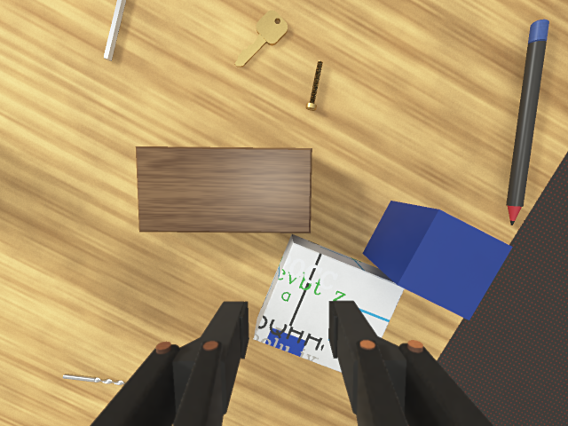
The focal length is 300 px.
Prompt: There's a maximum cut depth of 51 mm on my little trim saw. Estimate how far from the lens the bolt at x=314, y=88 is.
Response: 209 mm

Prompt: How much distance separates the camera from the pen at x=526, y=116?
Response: 208 mm

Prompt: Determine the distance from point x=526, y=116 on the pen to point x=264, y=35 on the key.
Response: 191 mm

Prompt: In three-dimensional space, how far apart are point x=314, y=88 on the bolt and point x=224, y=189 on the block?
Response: 95 mm

